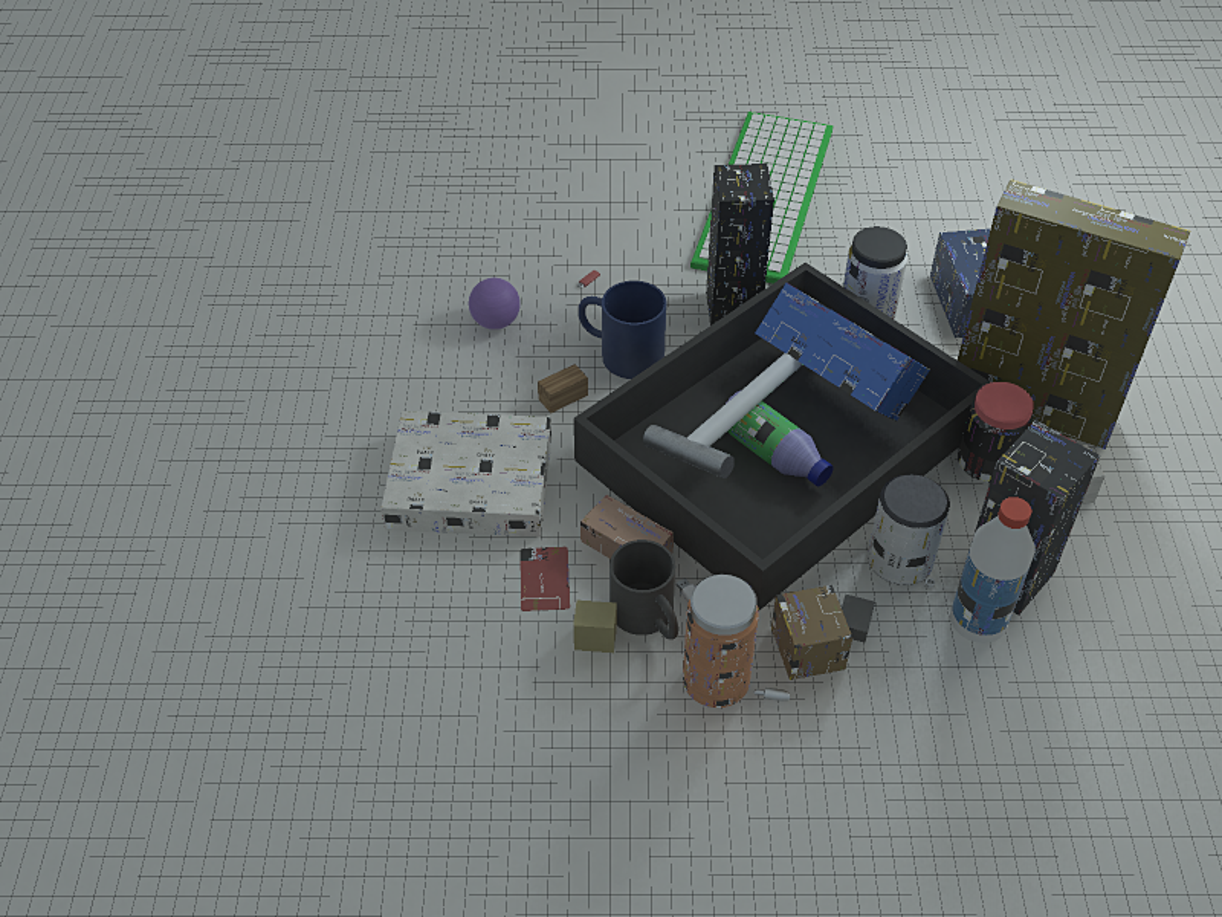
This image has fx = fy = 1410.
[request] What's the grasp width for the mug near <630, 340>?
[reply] 0.1 m
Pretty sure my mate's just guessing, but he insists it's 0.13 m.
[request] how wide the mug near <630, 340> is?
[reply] 0.1 m
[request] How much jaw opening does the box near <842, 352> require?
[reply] 0.07 m
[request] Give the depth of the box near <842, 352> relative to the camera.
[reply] 1.66 m
